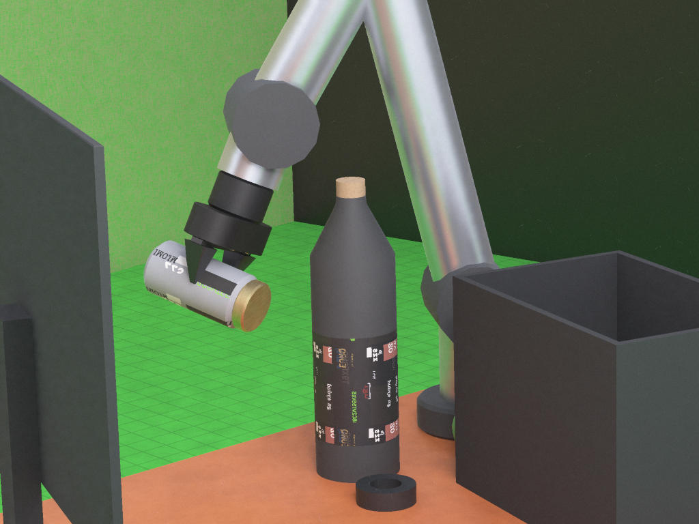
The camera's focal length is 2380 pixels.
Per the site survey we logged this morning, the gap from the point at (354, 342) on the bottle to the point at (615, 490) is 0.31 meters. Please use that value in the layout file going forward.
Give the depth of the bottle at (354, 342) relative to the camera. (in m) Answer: ~2.05 meters
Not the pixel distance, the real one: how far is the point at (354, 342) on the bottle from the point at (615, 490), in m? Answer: 0.31 meters
